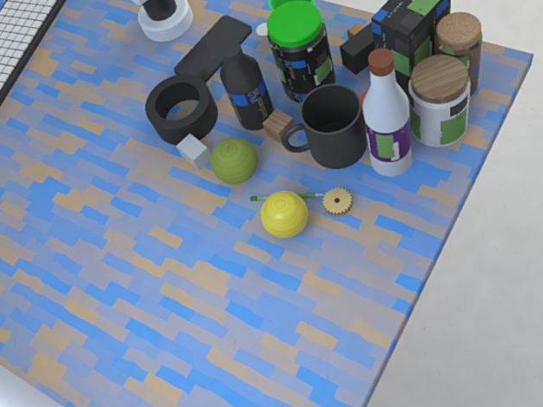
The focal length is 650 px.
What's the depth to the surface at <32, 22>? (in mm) 1278 millimetres.
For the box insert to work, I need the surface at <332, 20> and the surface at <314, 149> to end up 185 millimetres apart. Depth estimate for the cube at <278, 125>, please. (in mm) 1013 millimetres.
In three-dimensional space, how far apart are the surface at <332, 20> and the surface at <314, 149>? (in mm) 294 millimetres.
